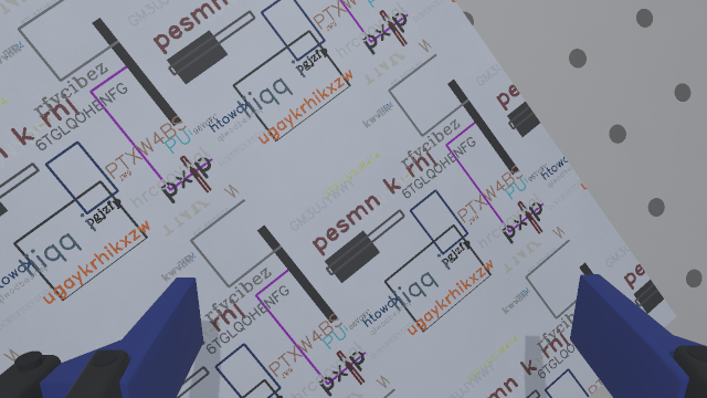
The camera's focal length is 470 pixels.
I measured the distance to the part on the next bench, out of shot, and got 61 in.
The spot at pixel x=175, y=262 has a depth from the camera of 6 in.
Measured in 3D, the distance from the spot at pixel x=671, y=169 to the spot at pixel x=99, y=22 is 9 in.
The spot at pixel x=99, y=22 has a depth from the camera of 6 in.
